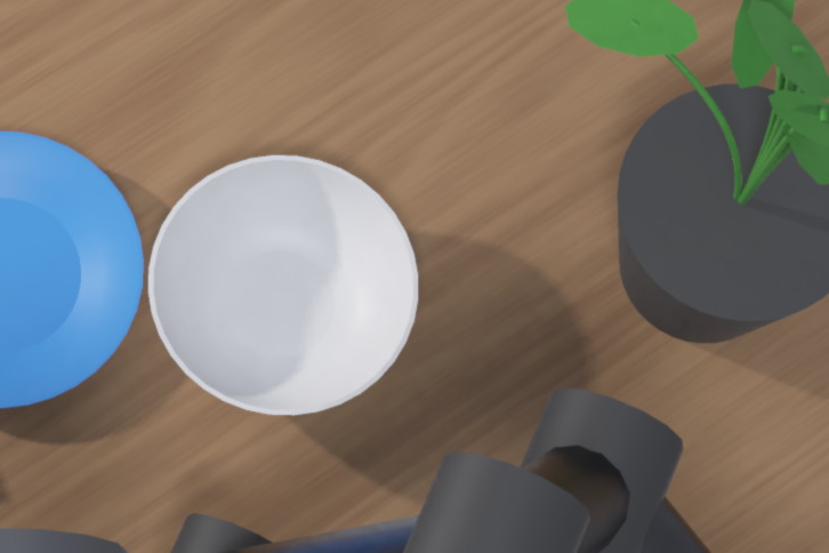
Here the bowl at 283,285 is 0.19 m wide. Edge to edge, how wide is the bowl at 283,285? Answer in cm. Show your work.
Physical size = 19.0 cm (your figure)
Answer: 19.0 cm
